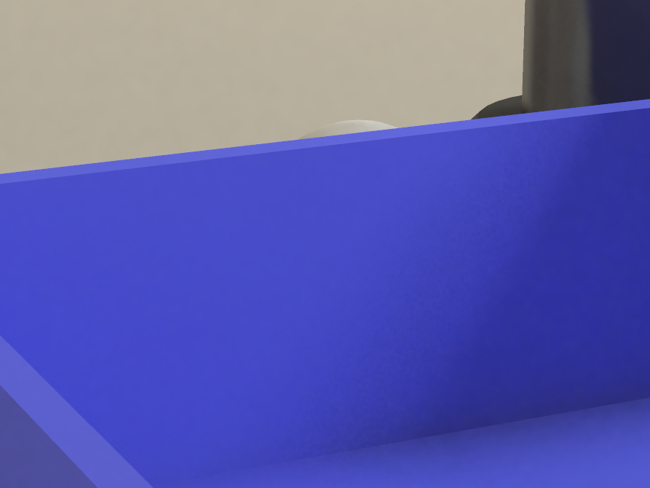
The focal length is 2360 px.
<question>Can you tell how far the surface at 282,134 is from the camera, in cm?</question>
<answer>434.8</answer>
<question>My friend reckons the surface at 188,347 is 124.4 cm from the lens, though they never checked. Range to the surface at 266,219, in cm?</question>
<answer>50.9</answer>
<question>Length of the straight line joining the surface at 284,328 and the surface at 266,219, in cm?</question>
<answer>2.6</answer>
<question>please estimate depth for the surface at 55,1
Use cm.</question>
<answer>548.9</answer>
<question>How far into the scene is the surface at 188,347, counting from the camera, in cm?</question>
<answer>51</answer>
